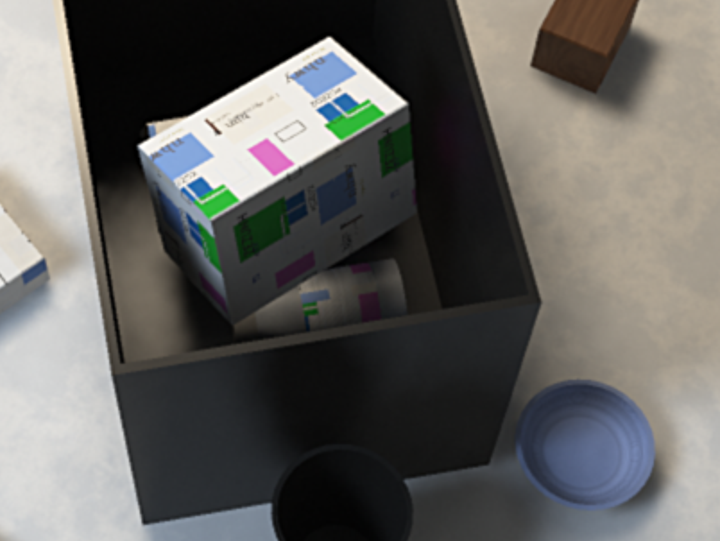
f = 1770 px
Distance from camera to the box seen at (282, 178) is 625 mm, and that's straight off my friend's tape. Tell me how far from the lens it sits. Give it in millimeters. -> 625 mm
